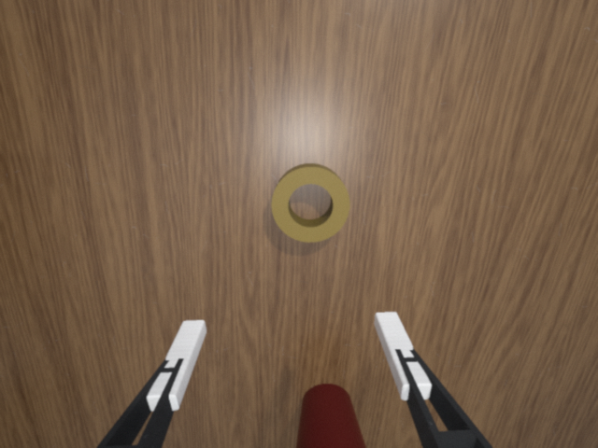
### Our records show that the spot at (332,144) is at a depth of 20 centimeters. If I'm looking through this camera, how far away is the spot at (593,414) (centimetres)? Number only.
27.3

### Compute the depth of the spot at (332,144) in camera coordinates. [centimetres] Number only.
20

